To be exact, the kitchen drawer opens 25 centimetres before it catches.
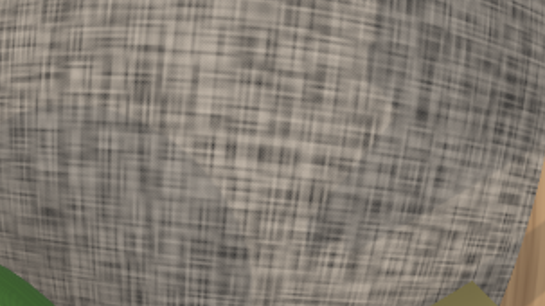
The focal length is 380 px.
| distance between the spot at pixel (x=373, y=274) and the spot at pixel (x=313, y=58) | 7.3 centimetres |
